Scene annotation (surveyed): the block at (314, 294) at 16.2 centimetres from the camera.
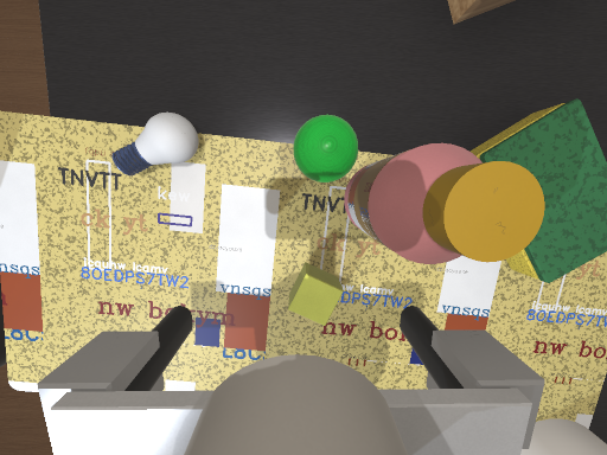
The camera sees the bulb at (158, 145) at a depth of 14.5 centimetres.
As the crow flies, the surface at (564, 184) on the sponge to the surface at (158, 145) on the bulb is 24.1 centimetres.
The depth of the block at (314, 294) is 16.2 centimetres.
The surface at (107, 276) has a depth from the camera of 18.6 centimetres.
